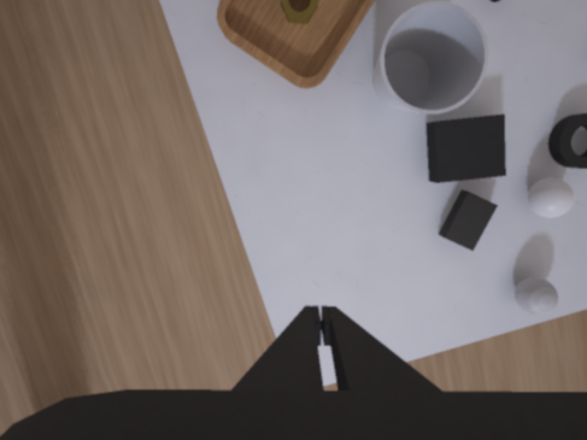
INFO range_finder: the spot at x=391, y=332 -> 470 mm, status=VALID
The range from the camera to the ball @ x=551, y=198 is 407 mm.
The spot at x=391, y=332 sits 470 mm from the camera.
